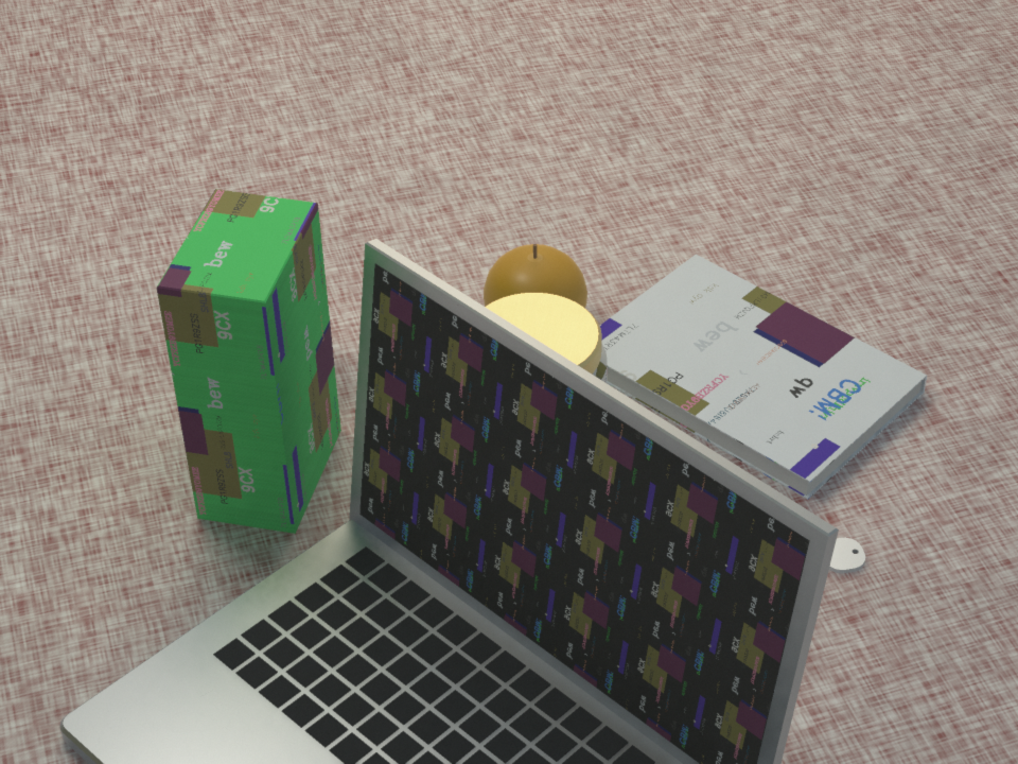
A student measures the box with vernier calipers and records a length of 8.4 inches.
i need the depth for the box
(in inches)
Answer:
43.7
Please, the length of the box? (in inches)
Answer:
8.4
